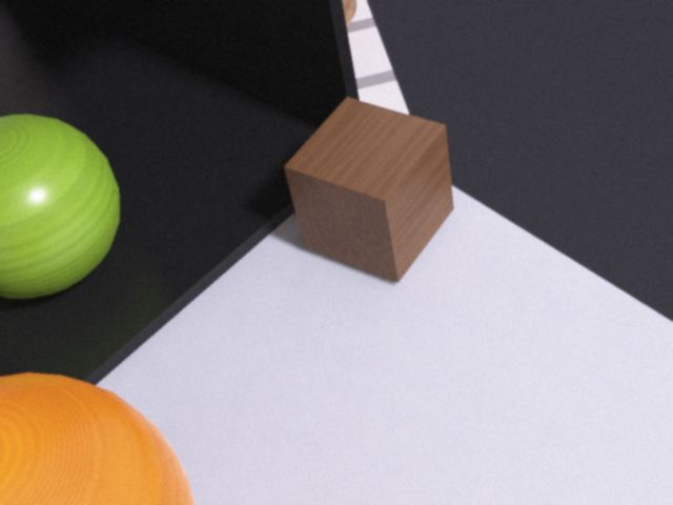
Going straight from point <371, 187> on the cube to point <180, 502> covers 12 cm.
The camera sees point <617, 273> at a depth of 120 cm.
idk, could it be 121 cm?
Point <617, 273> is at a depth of 120 cm.
